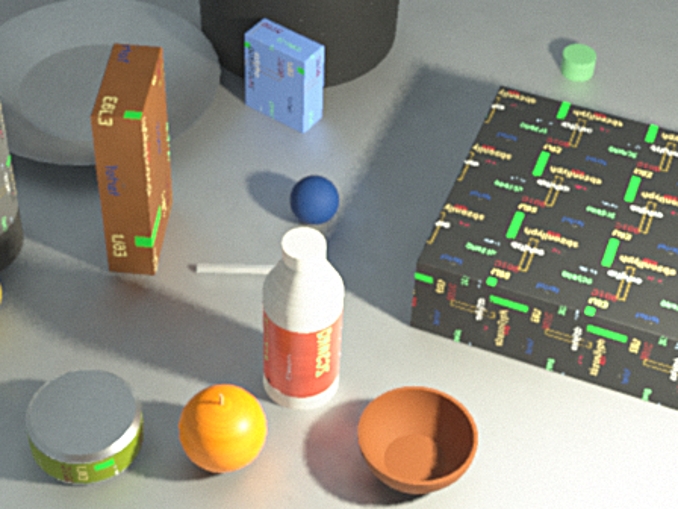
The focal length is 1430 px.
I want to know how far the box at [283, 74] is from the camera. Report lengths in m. 1.276 m.
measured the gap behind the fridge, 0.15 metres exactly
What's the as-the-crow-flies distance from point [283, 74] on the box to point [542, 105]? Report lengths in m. 0.231 m.
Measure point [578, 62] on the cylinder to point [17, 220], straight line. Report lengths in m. 0.549 m.
